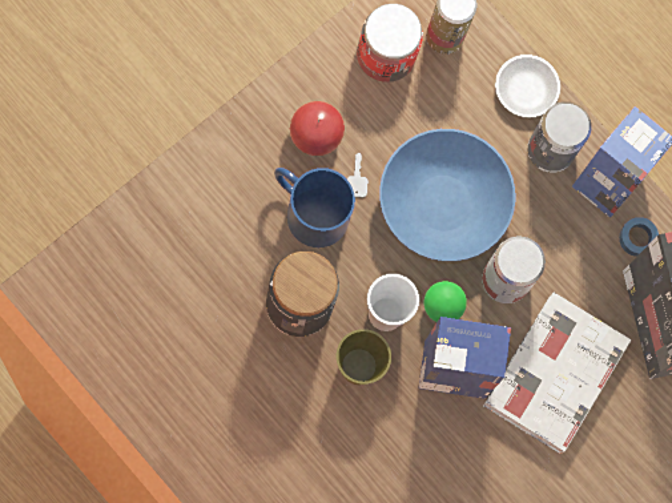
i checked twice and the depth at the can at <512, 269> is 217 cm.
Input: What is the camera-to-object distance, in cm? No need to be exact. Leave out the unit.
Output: 217
